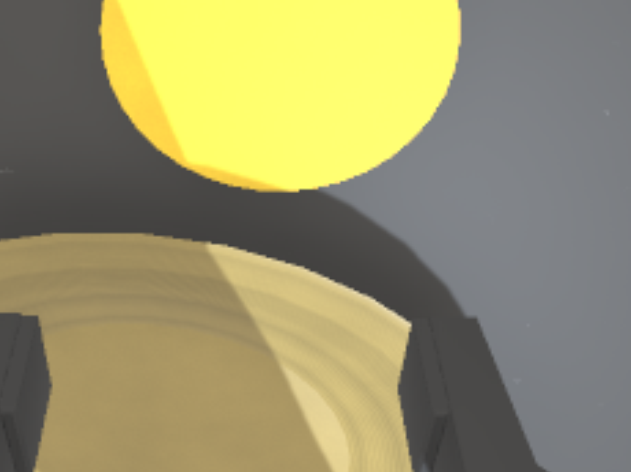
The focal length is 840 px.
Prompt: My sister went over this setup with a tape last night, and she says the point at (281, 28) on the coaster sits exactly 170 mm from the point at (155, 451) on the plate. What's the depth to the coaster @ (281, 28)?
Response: 196 mm.

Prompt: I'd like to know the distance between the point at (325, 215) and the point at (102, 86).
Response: 72 mm.

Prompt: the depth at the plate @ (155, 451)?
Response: 300 mm.

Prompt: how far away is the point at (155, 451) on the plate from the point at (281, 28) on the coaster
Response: 170 mm.

